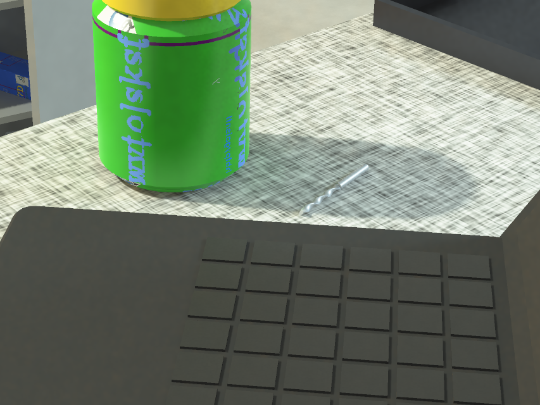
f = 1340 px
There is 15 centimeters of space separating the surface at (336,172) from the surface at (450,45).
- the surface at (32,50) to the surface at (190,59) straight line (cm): 117.6
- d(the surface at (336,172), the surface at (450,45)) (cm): 15
